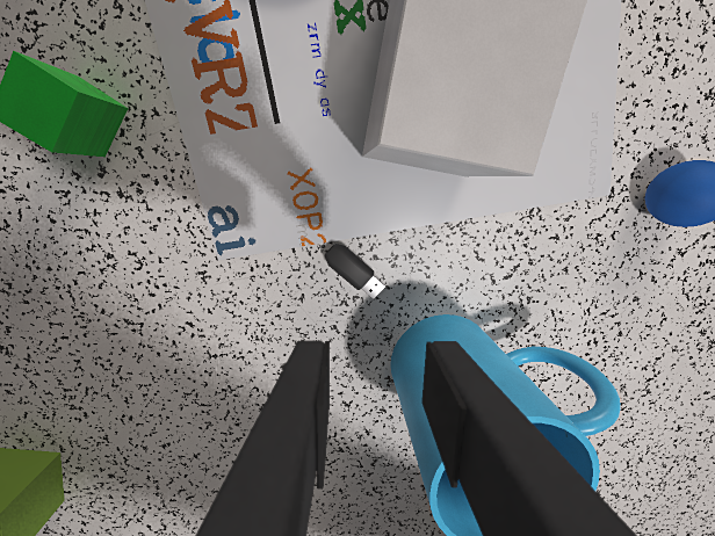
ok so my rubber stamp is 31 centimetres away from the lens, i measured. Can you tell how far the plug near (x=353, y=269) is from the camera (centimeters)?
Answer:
I'd say 20.7 centimetres.
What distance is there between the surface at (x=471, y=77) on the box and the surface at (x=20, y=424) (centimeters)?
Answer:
About 35.9 centimetres.
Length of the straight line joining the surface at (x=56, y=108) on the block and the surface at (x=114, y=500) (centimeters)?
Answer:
My estimate is 28.6 centimetres.
